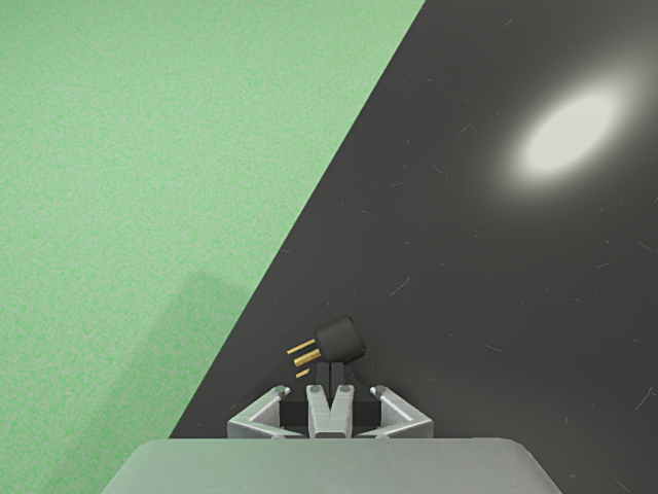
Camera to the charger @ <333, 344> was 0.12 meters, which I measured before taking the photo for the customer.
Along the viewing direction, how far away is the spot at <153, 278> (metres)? 0.746
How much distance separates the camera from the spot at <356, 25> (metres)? 1.106
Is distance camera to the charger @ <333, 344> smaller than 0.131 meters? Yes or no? yes
